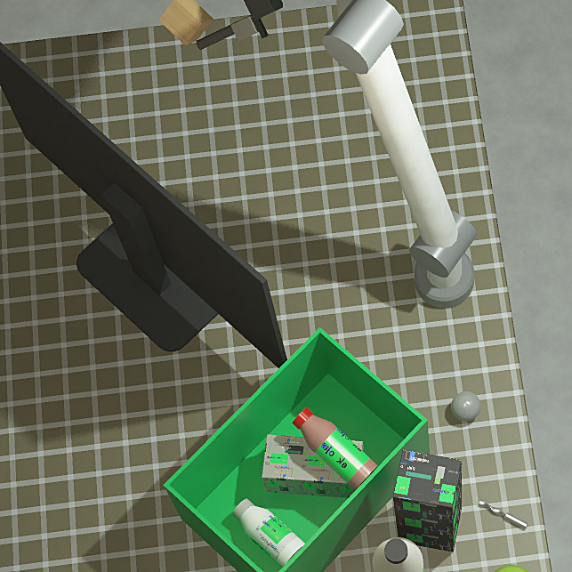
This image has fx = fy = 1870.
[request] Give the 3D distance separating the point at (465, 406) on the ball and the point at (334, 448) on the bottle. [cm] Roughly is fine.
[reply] I get 22 centimeters.
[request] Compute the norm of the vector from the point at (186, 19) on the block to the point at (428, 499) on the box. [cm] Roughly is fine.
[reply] 72 centimeters or so.
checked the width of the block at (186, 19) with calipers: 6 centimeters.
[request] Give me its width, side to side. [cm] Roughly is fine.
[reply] 6 centimeters
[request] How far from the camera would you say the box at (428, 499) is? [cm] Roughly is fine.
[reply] Depth: 249 centimeters.
